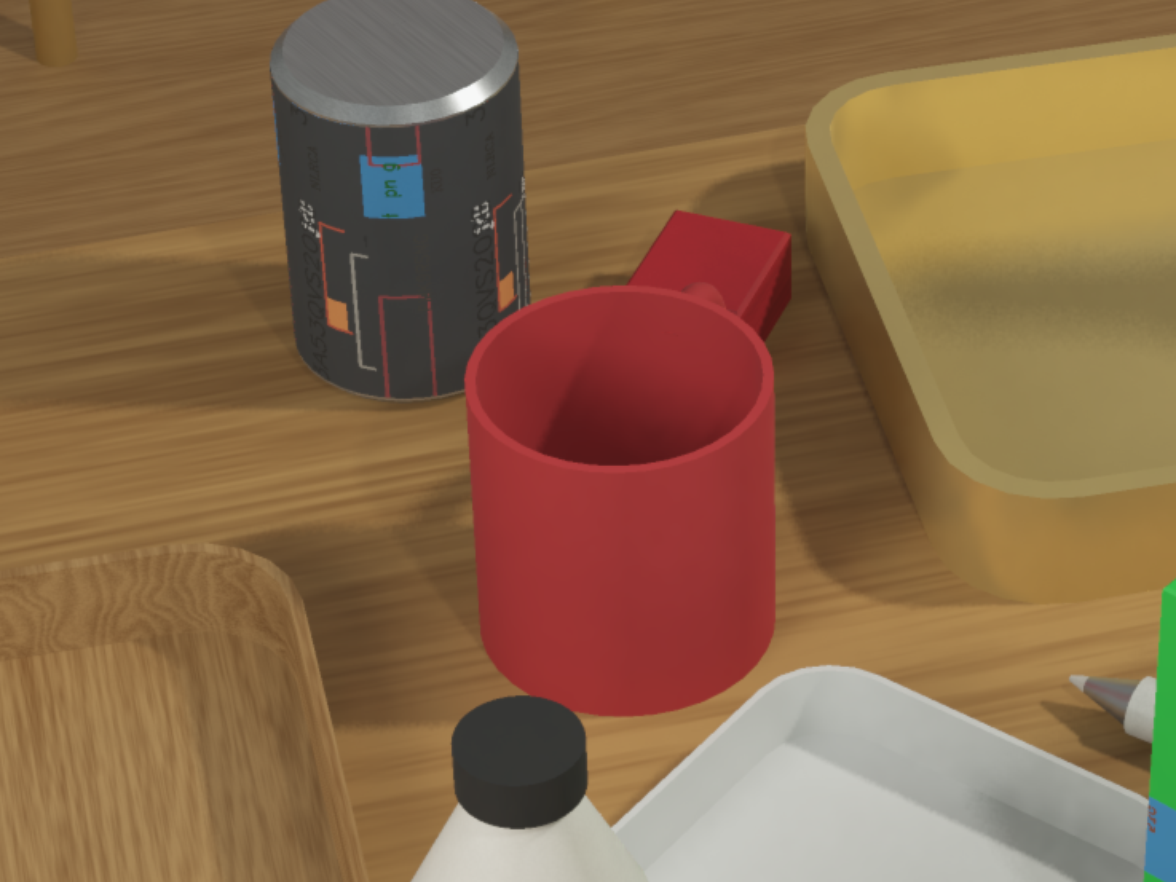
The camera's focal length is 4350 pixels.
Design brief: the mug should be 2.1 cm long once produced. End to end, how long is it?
about 12.2 cm

